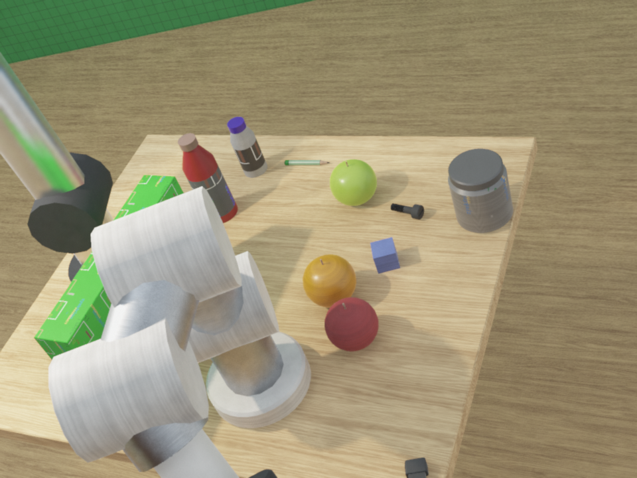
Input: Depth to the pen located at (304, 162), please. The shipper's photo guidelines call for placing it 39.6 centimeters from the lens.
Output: 150.9 centimeters.
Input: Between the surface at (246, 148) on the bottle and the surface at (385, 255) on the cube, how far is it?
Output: 36.1 centimeters.
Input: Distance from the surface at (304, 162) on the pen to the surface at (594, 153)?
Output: 137 centimeters.
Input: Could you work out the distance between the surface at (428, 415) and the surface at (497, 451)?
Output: 97.6 centimeters.
